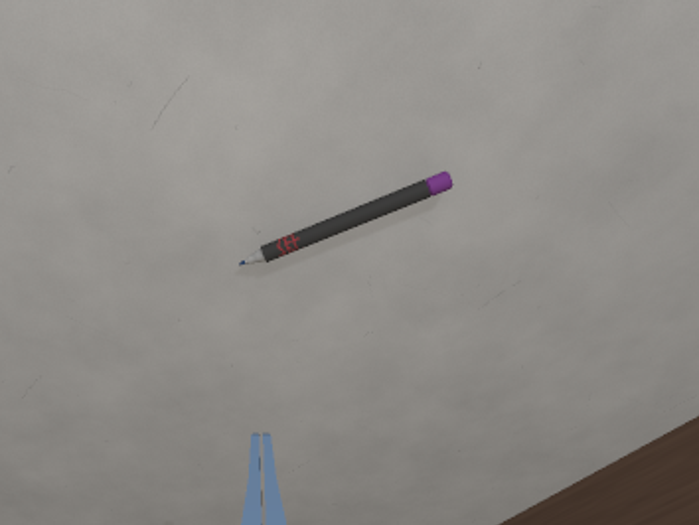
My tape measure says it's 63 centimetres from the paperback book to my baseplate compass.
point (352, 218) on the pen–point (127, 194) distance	10 centimetres
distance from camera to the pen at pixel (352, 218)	22 centimetres
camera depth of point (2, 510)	32 centimetres
